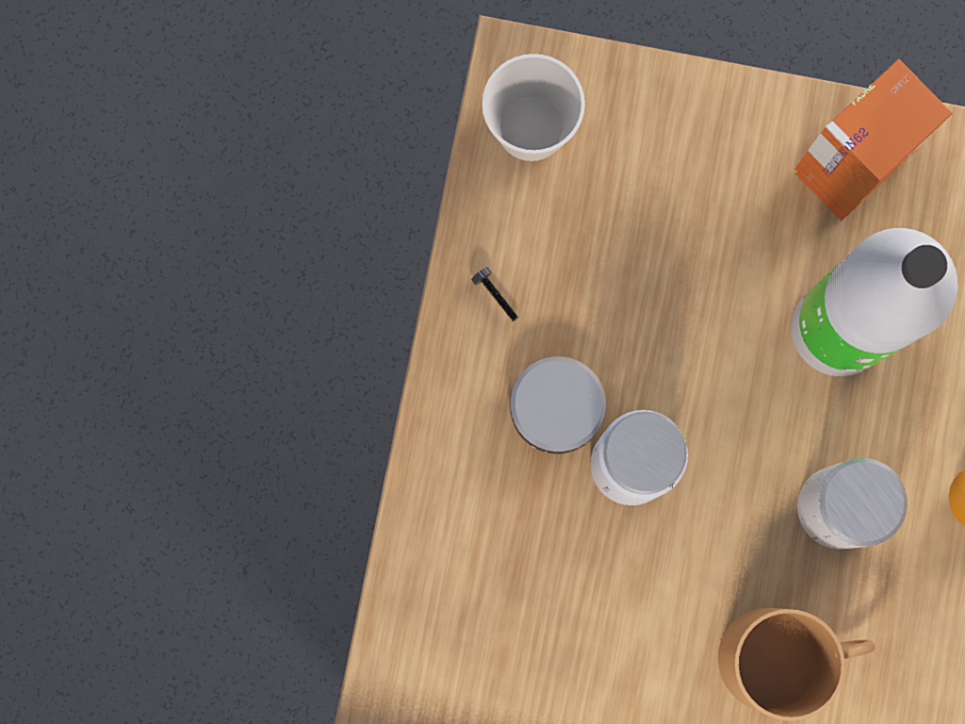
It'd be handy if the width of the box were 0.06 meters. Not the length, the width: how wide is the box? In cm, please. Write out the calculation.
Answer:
Depth ≈ 140.5 cm
Edge pixels: (842, 111), (897, 168)
Span in the image = sqrt((897 - 842)^2 + (168 - 111)^2) = 79 px
Focal length ≈ 1690 px
True span = depth * span in the image / focal length = 140.5 * 79 / 1690 = 6.6 cm
